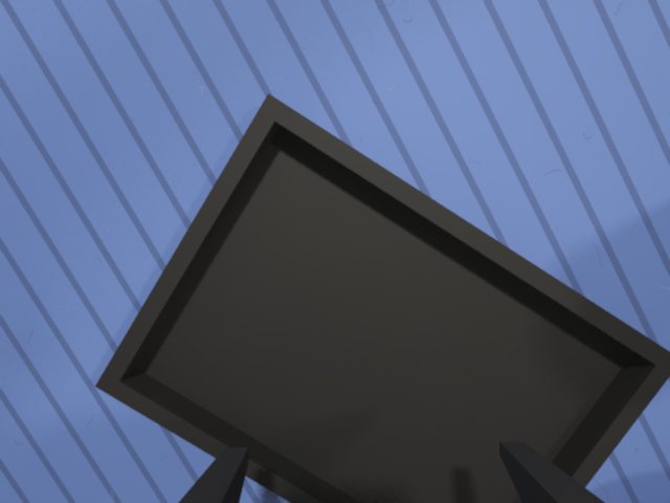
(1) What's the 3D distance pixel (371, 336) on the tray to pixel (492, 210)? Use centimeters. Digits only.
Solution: 7.2
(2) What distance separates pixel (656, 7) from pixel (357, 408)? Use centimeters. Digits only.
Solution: 19.8
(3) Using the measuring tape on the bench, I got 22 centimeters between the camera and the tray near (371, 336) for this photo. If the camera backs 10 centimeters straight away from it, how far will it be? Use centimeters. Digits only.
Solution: 32
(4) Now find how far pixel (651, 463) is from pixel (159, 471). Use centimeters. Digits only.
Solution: 21.5
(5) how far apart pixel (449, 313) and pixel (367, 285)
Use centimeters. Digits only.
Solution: 3.6
